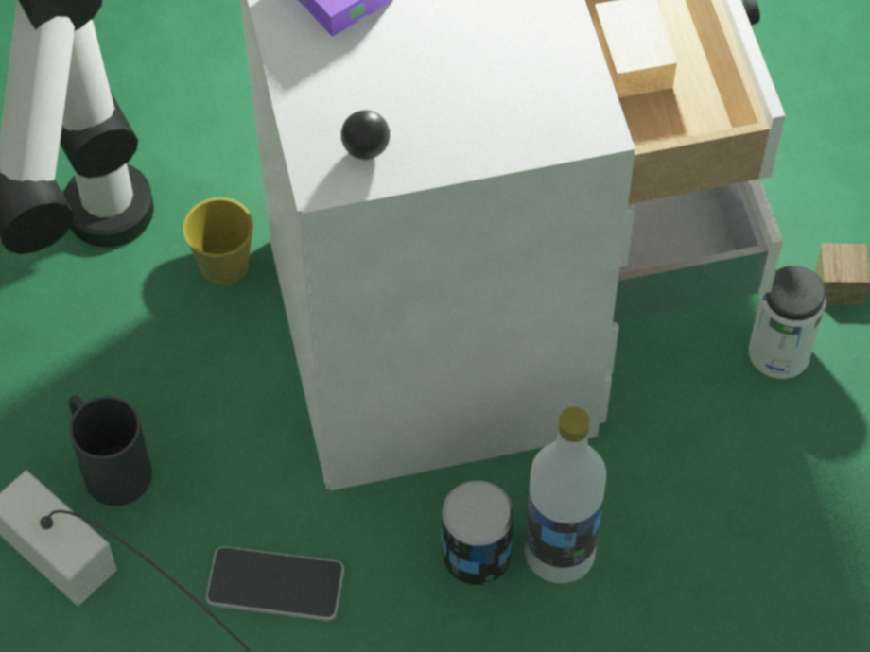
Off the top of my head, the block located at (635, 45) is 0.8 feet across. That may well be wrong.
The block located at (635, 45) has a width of 0.2 feet.
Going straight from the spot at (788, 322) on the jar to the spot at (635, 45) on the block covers 1.4 feet.
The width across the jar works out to 0.2 feet.
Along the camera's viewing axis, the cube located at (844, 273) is 8.1 feet out.
